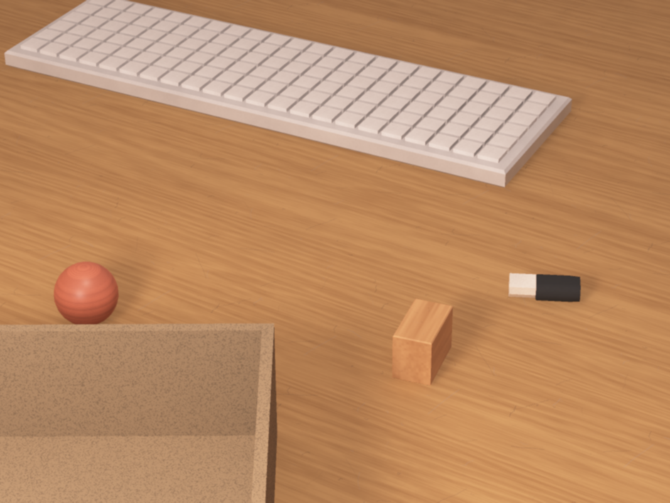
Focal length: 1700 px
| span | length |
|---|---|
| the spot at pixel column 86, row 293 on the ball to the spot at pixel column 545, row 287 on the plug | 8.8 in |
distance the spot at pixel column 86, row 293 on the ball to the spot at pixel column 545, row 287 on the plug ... 8.8 in.
